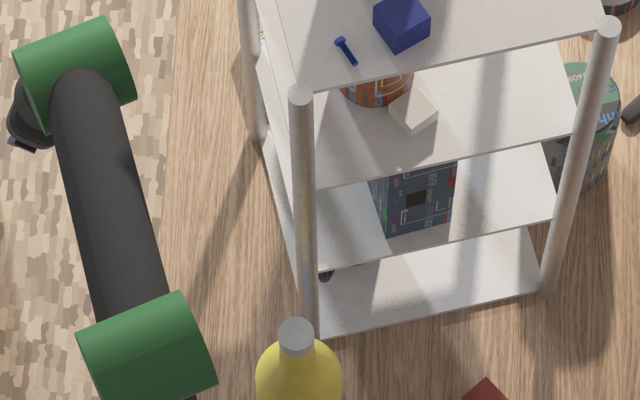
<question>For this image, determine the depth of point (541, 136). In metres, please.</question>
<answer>Its depth is about 1.81 meters.</answer>
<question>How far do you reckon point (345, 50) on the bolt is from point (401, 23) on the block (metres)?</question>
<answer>Roughly 0.05 meters.</answer>
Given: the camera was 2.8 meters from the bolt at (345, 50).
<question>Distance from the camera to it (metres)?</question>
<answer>It's 2.8 meters away.</answer>
